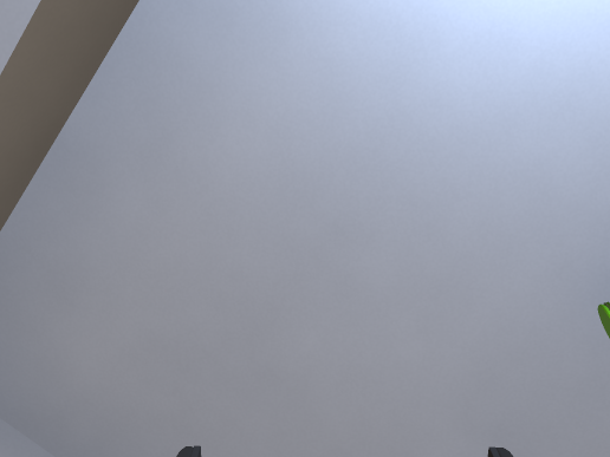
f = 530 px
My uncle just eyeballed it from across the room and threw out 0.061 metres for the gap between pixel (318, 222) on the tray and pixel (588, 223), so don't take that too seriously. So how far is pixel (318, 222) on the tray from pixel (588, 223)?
About 0.064 metres.
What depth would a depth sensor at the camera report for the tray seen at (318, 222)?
About 0.132 metres.
